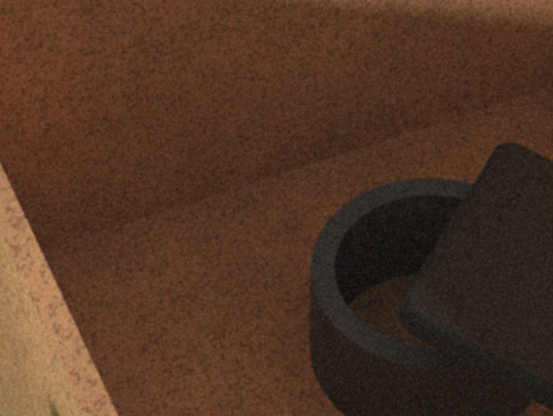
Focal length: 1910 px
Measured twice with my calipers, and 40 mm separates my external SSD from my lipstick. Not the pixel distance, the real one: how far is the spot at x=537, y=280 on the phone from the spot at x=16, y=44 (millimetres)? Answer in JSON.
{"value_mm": 209}

